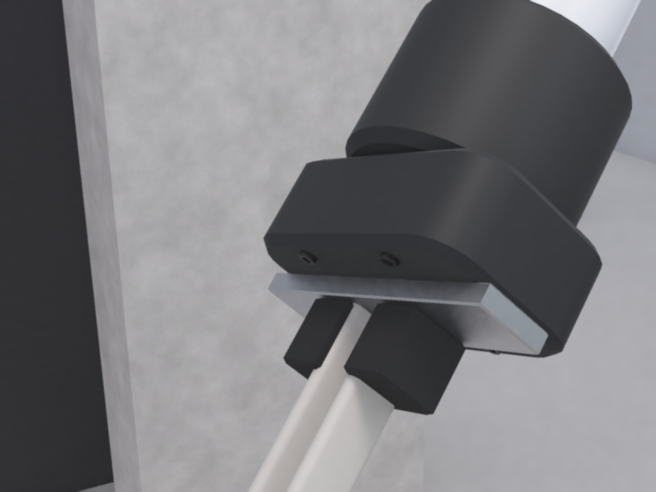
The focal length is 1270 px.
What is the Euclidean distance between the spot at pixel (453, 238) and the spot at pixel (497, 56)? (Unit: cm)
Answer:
5.5 cm
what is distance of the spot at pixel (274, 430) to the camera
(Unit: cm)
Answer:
187.7 cm
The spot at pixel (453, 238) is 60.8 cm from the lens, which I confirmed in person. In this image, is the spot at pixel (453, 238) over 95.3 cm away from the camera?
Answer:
Nope
